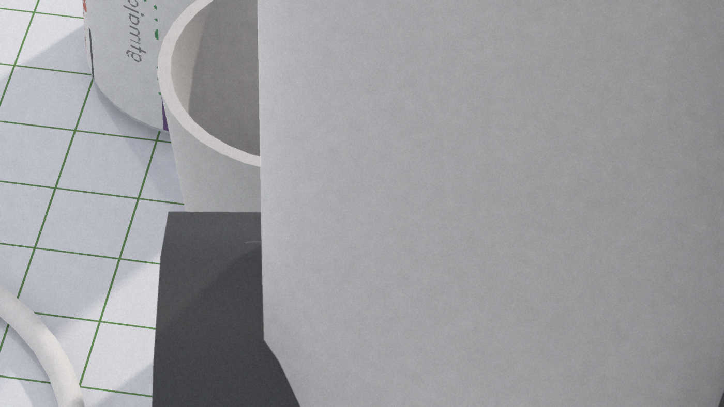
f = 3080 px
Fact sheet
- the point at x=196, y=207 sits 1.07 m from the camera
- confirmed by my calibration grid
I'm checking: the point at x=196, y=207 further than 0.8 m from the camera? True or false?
True
